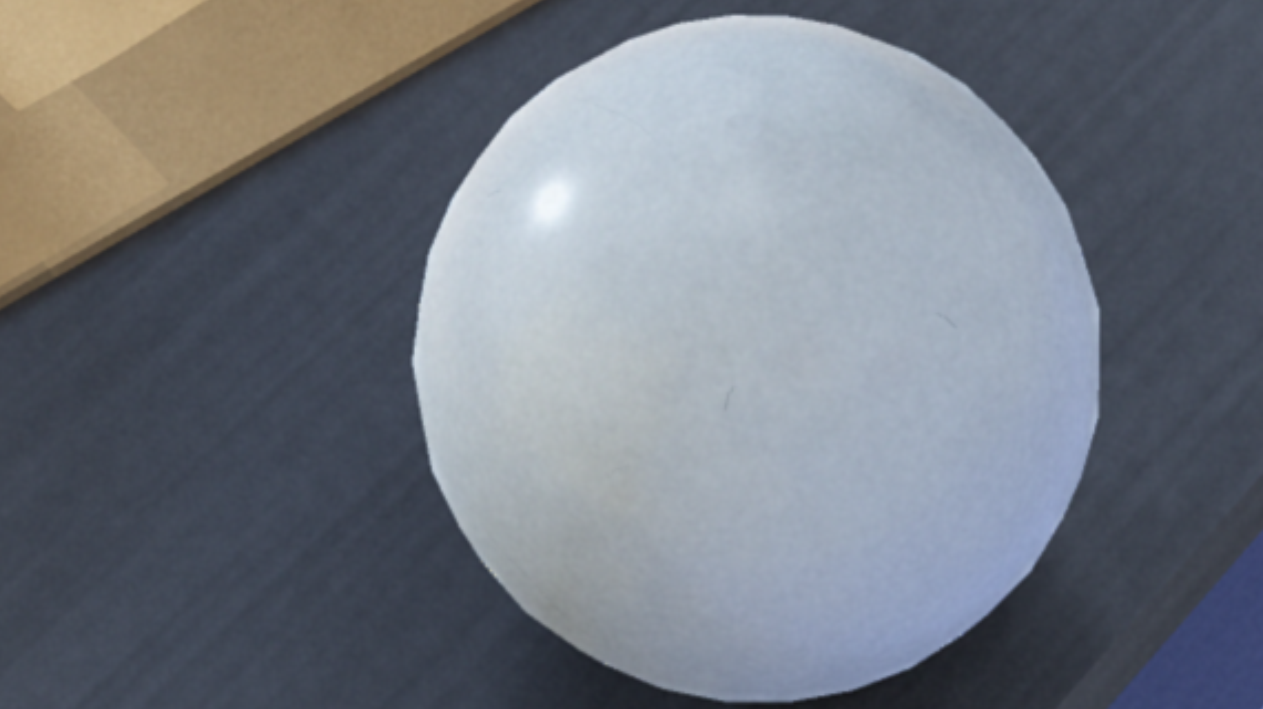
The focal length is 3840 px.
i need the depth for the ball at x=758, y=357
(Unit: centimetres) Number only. 22
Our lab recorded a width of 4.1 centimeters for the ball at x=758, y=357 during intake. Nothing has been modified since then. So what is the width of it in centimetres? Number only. 4.1
